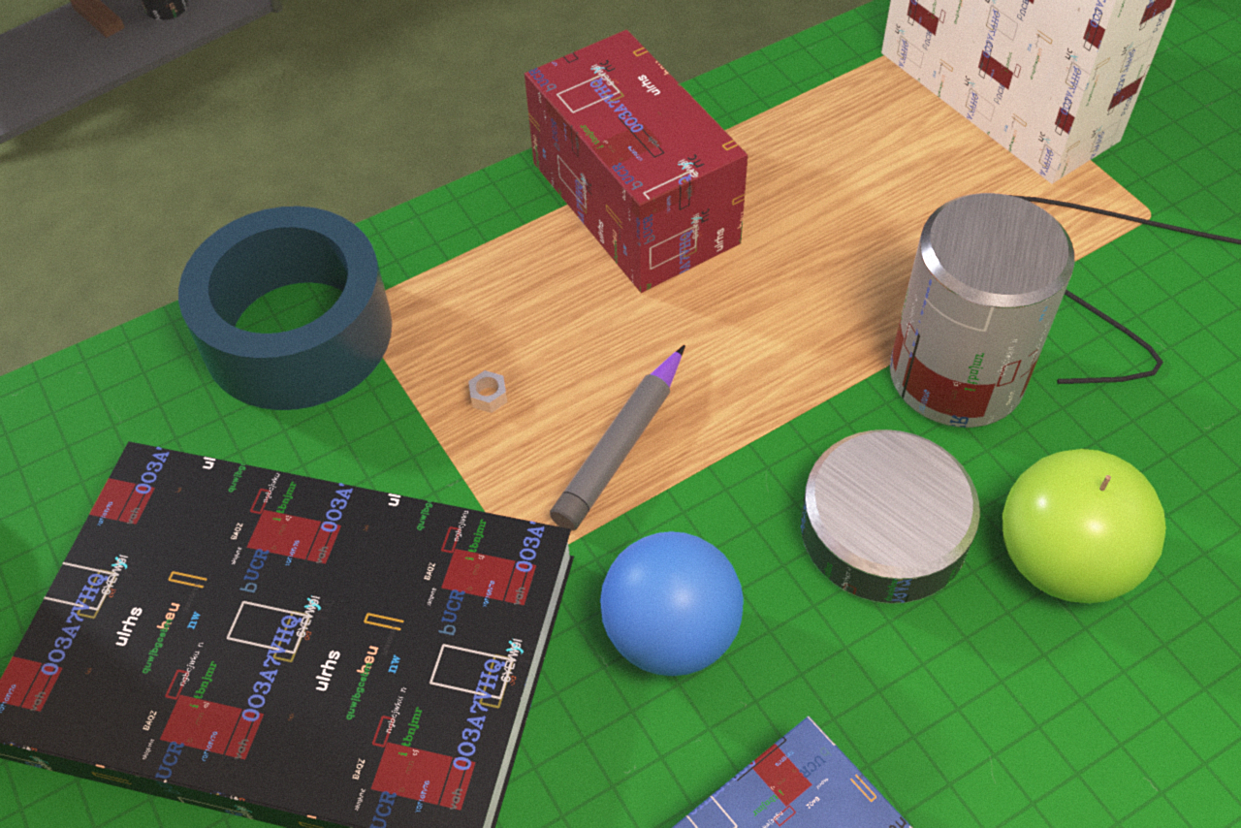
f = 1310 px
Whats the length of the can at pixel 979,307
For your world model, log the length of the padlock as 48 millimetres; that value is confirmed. 125 millimetres
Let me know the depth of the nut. 725 millimetres
